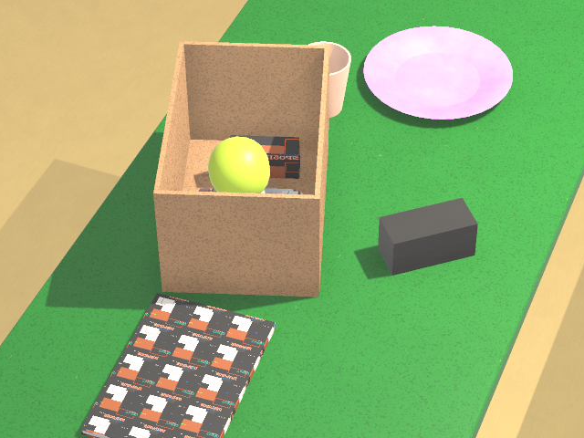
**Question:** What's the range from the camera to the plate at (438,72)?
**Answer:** ~2.41 m

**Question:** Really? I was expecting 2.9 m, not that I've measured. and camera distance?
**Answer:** ~2.41 m

